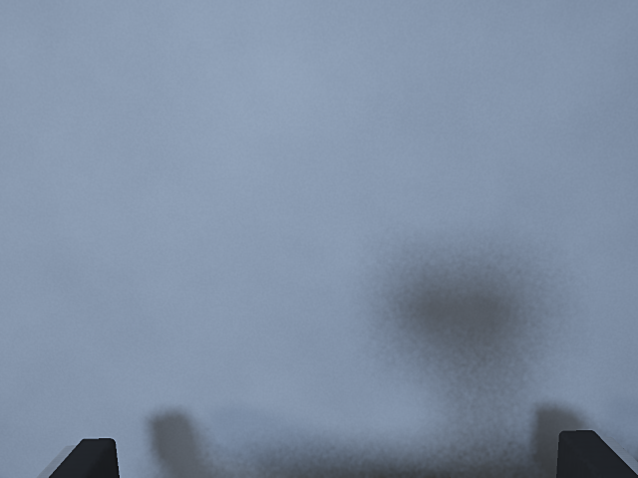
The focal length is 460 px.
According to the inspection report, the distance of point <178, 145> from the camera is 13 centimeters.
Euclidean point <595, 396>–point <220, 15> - 16 centimeters
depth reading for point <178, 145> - 13 centimeters
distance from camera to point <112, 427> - 15 centimeters
